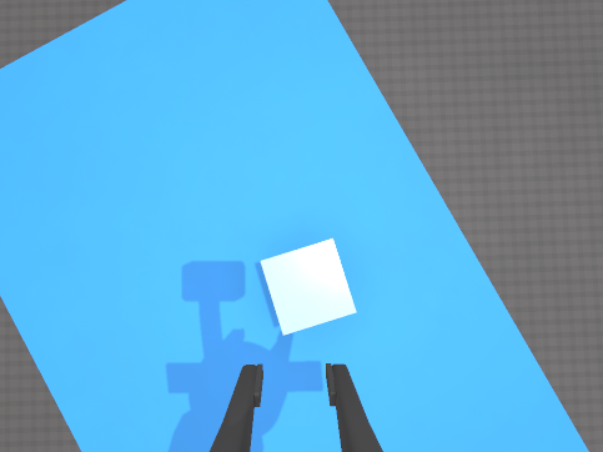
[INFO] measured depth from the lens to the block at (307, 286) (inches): 8.7
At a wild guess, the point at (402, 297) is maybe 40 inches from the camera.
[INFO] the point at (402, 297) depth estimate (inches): 10.4
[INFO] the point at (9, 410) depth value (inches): 9.7
